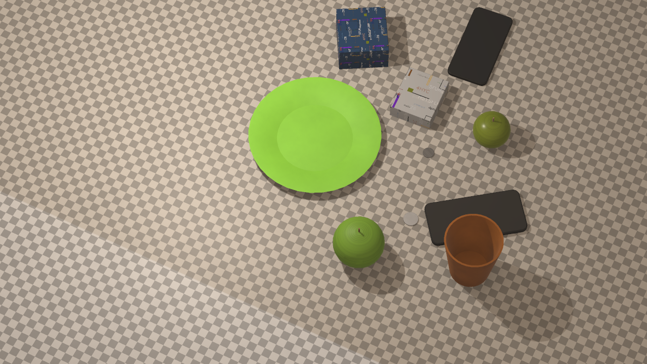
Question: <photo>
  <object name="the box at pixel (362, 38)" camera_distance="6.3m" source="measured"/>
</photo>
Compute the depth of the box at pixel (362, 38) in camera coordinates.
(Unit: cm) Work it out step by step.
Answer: Depth = 630.0 cm (from the question)
There's nothing to calculate: the depth is 630.0 cm.
